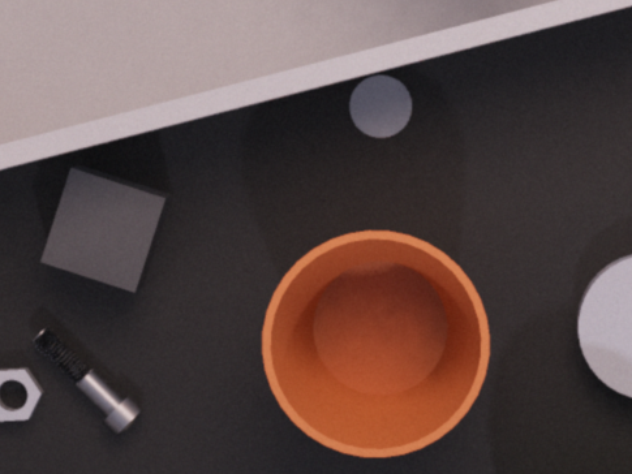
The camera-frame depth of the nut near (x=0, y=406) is 1.4 m.
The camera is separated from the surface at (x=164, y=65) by 1.4 m.
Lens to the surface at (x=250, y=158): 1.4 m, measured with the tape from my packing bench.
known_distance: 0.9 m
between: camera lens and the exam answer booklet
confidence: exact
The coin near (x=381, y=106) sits 1.4 m from the camera.
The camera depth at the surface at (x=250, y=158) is 1.4 m.
